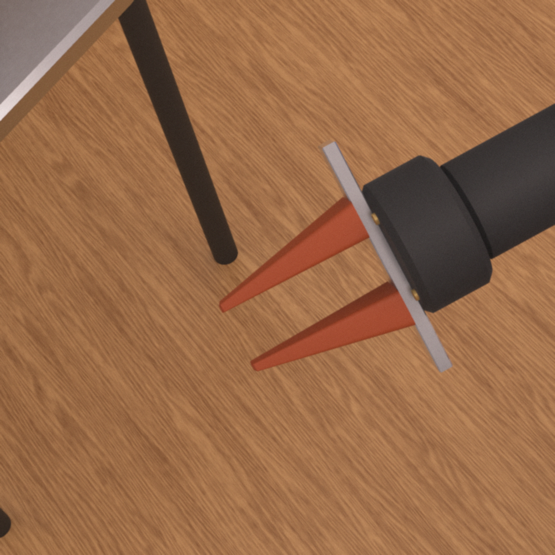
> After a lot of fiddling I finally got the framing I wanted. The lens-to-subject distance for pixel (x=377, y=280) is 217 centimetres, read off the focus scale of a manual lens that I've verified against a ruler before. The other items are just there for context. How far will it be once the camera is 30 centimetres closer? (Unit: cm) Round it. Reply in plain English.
That comes to 187 centimetres.
